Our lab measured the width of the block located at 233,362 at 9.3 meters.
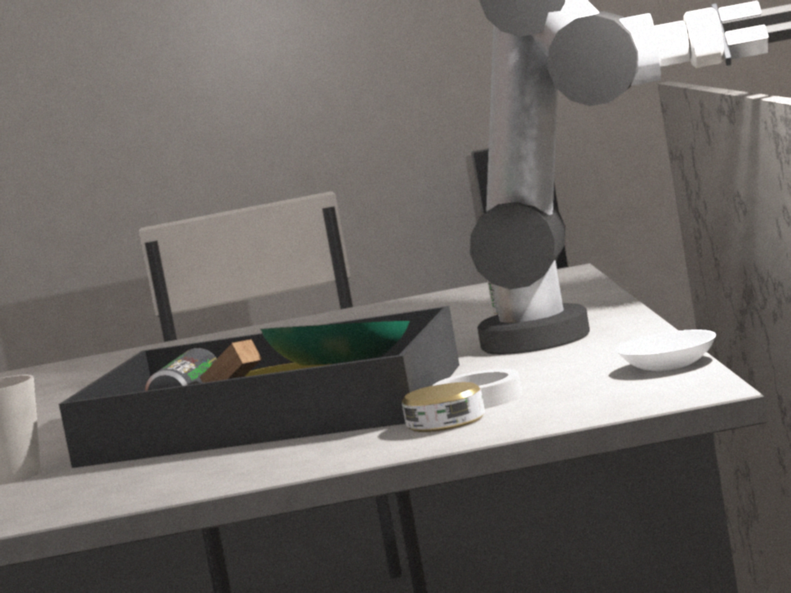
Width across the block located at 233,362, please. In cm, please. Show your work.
9.3 meters can't be right, so I'll go by the picture.
Distance from the camera ≈ 228.1 cm
Edge pixels: (221, 355), (242, 376)
Span in pixels = √((242 − 221)² + (376 − 355)²) = 30 px
Focal length ≈ 2020 px
Actual span = distance from the camera × span in pixels ÷ focal length = 228.1 × 30 ÷ 2020 = 3.4 cm
